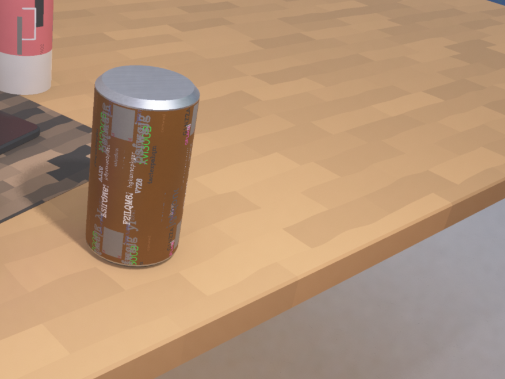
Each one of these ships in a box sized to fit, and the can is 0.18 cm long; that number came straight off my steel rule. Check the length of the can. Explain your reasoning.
0.18 cm can't be right, so I'll go by the picture.
Distance: about 46.8 cm
Opposite edges: (122, 266), (150, 66)
Apparent span = sqrt((150 - 122)^2 + (266 - 66)^2) = 202 px
Focal length: about 710 px
Physical span = distance * apparent span / focal length = 46.8 * 202 / 710 = 13.3 cm
